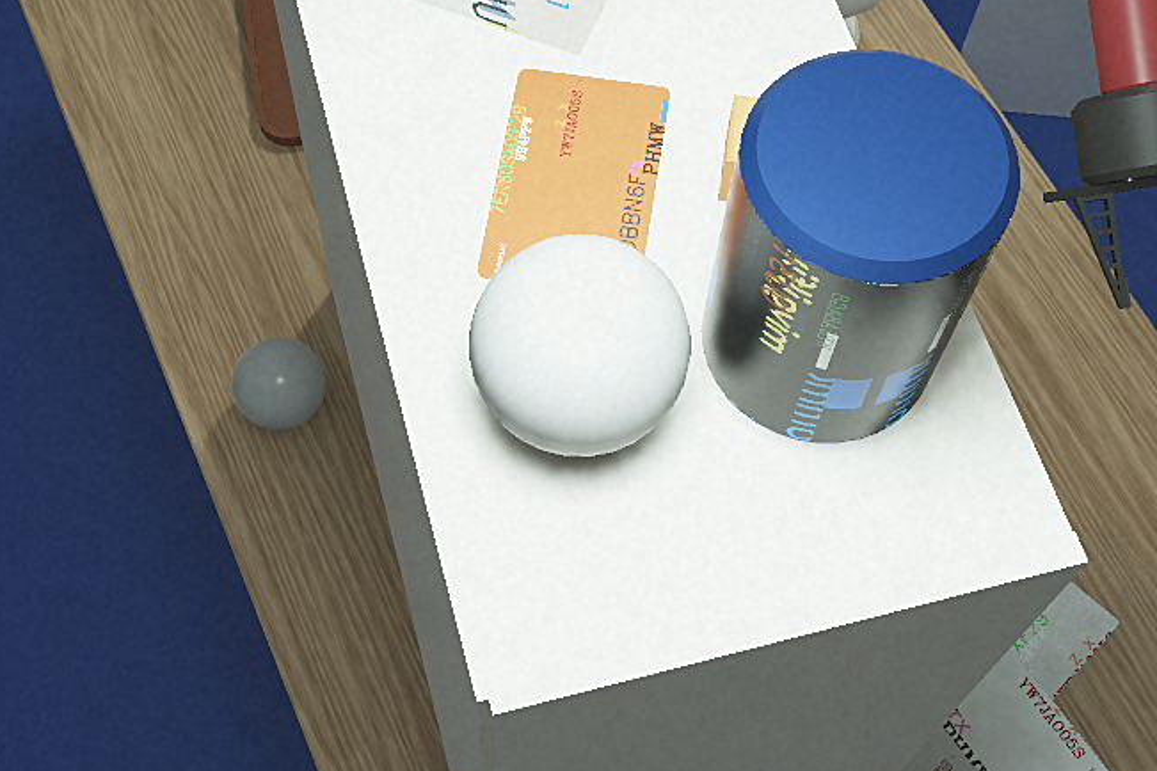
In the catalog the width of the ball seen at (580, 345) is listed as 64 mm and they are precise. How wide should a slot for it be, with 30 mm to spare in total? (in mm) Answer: 94 mm
